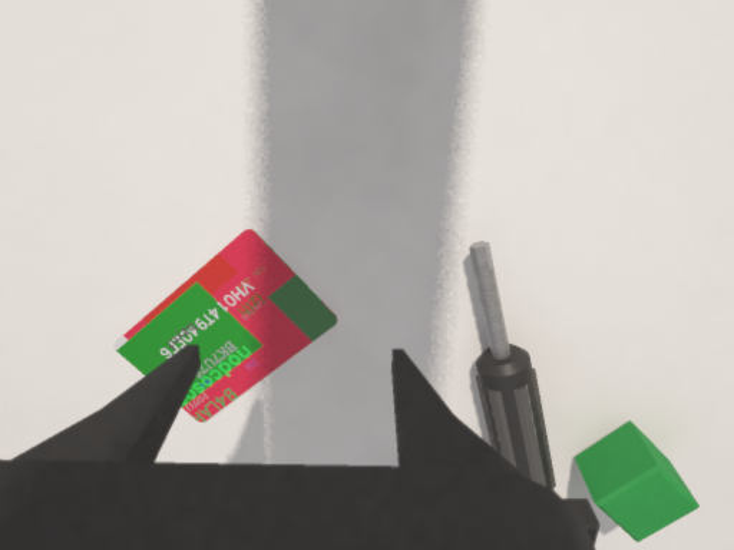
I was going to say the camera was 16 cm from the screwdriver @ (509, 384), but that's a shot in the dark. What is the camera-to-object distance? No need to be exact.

~21 cm.

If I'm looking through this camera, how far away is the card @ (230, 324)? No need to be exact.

~23 cm.

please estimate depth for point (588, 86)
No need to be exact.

~19 cm.

